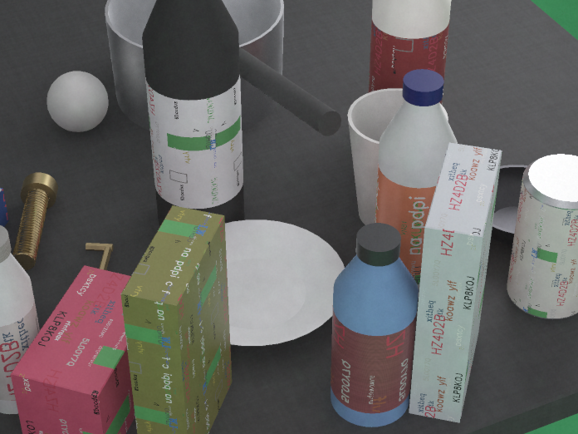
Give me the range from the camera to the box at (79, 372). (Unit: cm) 88.7 cm
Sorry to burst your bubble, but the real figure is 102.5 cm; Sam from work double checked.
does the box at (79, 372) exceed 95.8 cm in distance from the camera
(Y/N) Y
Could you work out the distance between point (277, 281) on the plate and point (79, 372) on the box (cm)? 26.2 cm
